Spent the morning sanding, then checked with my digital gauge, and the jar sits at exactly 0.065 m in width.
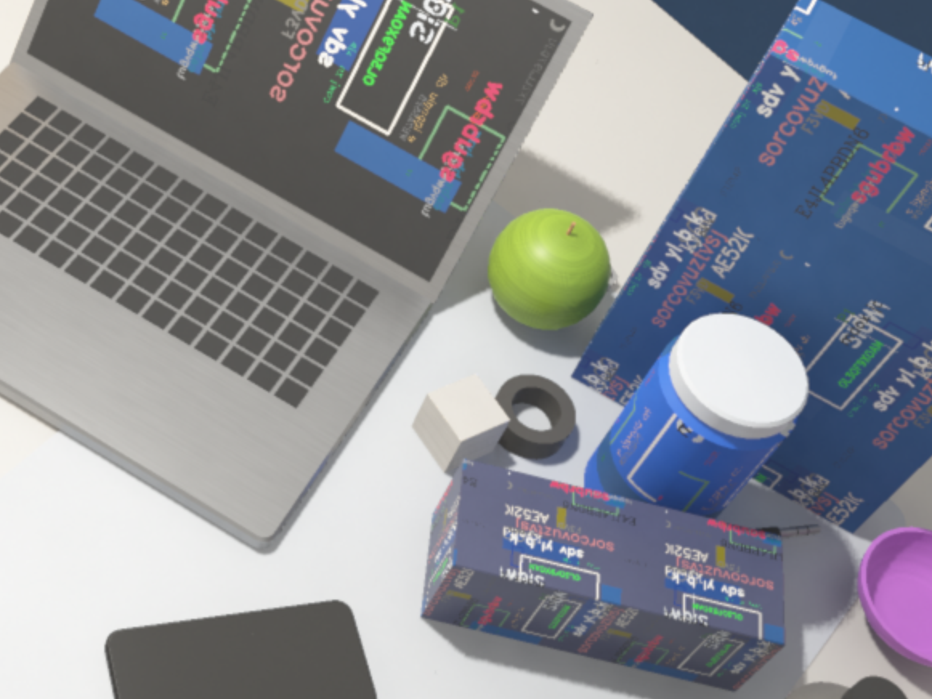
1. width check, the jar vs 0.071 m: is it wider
No.
